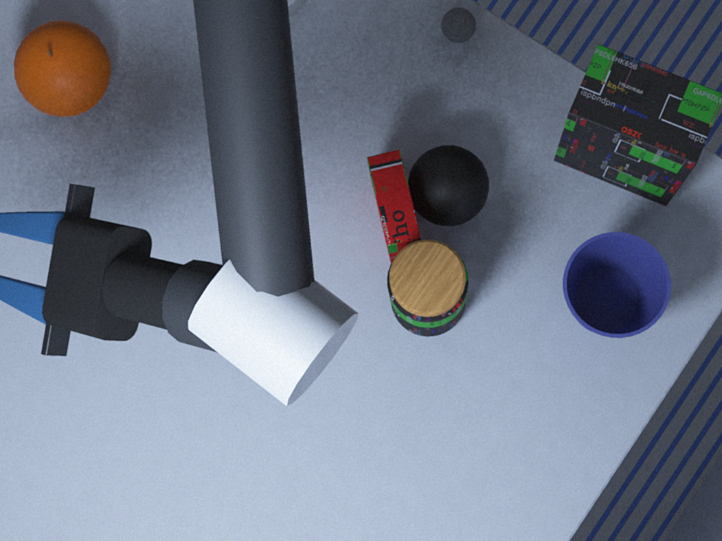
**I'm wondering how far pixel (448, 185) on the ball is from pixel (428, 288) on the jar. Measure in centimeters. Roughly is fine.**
11 centimetres

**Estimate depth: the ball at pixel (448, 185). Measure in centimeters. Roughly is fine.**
121 centimetres

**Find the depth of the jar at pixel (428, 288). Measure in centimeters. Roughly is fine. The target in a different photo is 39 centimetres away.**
114 centimetres

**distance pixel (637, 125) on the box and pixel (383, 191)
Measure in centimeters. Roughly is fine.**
20 centimetres

